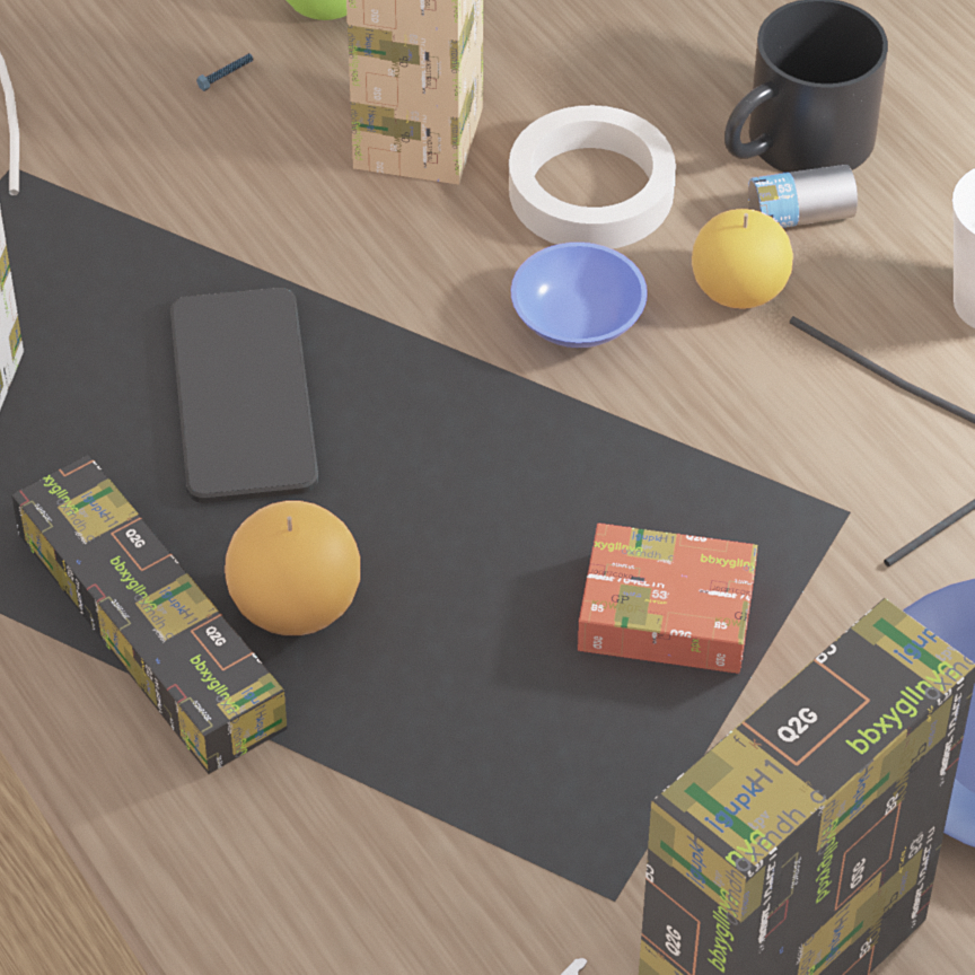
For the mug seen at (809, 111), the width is 0.08 metres.
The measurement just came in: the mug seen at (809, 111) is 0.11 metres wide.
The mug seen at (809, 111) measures 0.11 metres across.
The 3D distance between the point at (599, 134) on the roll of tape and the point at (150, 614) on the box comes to 0.64 metres.
